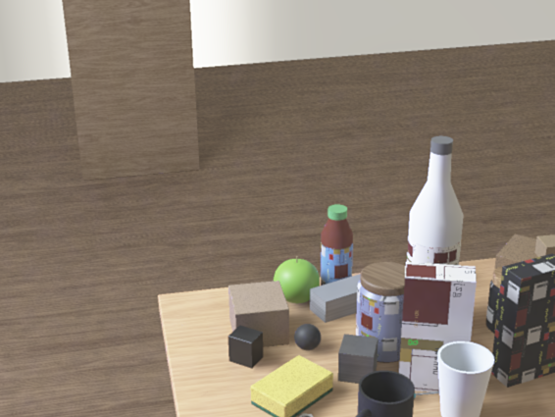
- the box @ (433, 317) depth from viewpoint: 1.21 meters
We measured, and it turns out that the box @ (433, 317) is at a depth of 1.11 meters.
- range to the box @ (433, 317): 1.11 meters
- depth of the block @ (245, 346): 1.21 meters
